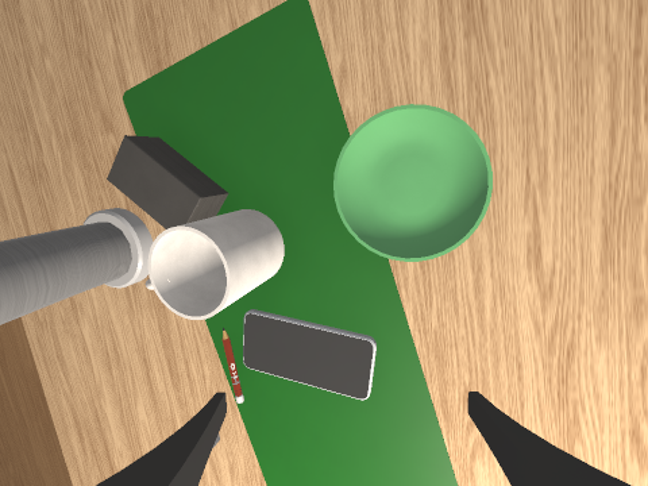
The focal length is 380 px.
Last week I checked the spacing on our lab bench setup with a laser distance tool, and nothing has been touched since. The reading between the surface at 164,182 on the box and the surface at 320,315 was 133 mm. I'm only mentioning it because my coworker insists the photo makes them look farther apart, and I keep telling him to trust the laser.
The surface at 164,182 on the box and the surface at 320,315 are 133 mm apart.
